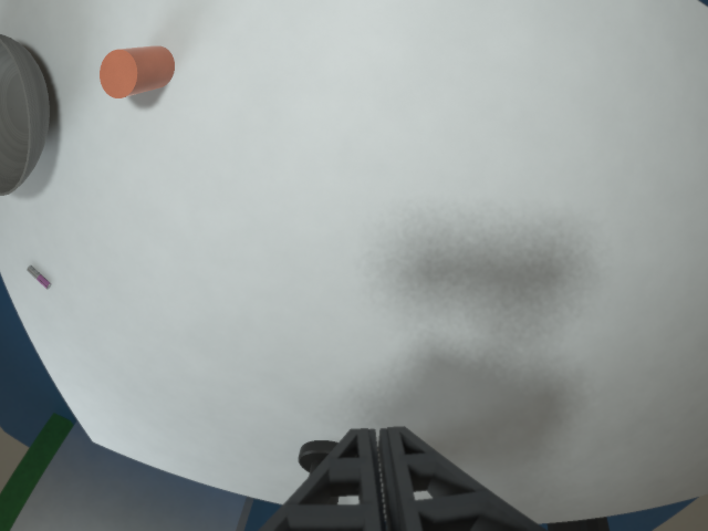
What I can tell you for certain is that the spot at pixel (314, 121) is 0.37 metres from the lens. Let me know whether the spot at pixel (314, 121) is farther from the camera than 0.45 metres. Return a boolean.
False
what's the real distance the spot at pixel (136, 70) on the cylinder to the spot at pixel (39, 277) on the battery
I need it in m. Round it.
Approximately 0.5 metres
